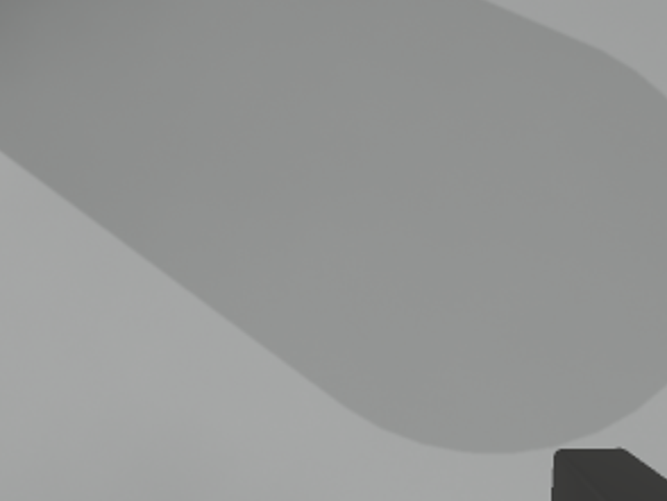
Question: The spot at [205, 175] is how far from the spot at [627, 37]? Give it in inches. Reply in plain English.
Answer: As the crow flies, the spot at [627, 37] to the spot at [205, 175] is 4 in.

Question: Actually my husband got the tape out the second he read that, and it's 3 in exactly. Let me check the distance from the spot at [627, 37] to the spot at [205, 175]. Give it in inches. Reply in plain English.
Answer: Taking depth into account, the spot at [627, 37] and the spot at [205, 175] are 3 in apart.

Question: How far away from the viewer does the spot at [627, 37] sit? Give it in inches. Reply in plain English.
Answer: Seen from the camera, the spot at [627, 37] lies at a depth of 6 in.

